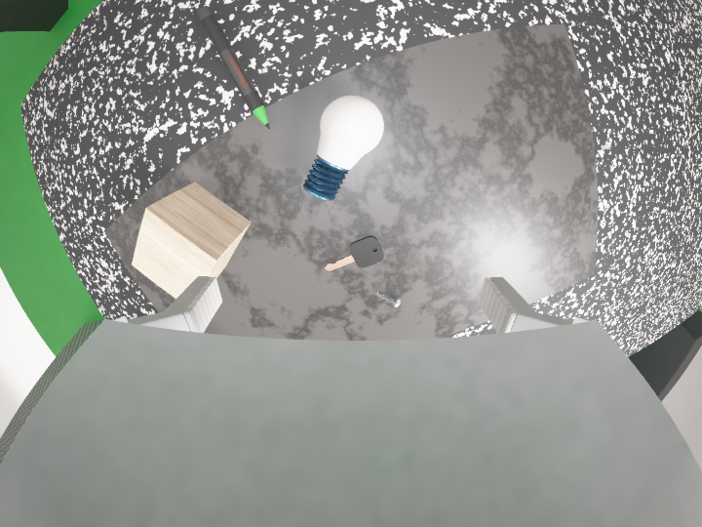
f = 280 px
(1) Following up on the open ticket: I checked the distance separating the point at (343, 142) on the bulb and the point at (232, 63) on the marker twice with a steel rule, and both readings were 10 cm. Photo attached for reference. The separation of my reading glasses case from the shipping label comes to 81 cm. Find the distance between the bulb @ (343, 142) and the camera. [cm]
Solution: About 14.5 cm
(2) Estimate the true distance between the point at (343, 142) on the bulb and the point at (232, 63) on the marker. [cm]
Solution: 10 cm
